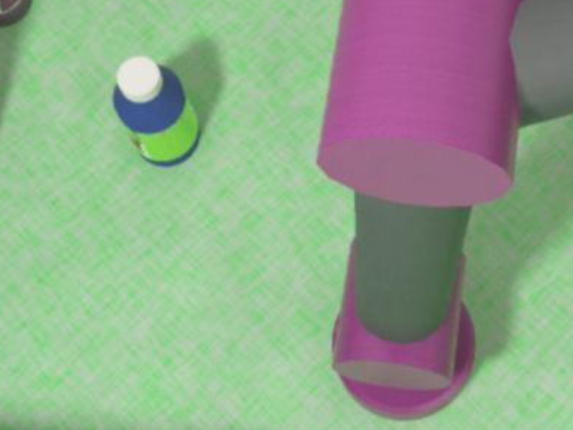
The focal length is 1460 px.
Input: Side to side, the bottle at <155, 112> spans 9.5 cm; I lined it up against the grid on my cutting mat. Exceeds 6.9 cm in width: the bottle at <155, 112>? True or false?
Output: True
